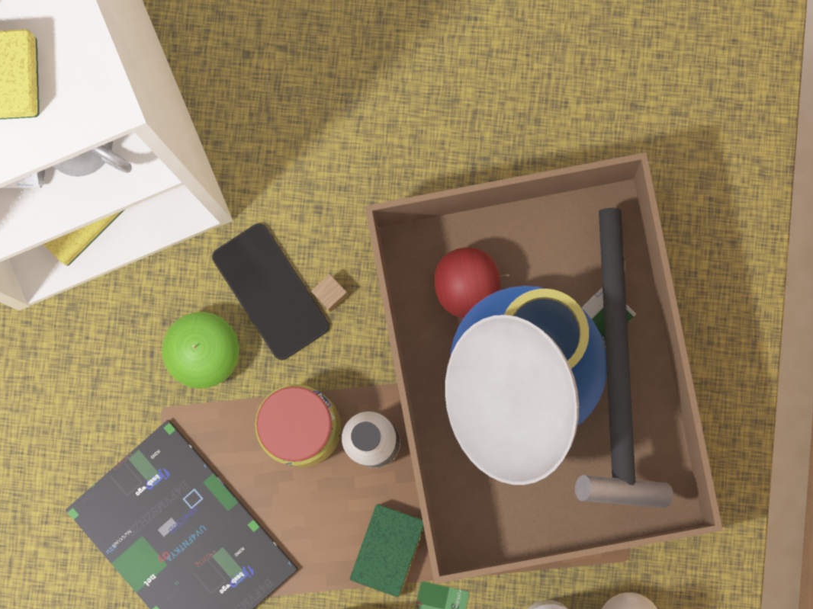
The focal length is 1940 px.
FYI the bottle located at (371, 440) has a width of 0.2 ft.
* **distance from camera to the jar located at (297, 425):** 6.4 ft
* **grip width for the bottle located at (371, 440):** 0.2 ft
